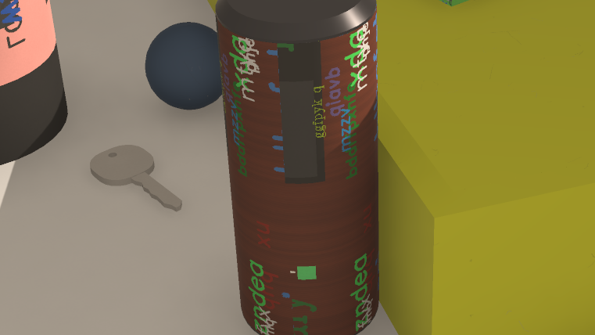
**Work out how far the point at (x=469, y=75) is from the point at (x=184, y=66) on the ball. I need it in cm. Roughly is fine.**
approx. 15 cm

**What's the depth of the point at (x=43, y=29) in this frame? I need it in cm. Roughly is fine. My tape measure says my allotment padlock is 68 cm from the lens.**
approx. 55 cm

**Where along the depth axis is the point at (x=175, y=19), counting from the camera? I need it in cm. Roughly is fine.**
approx. 68 cm

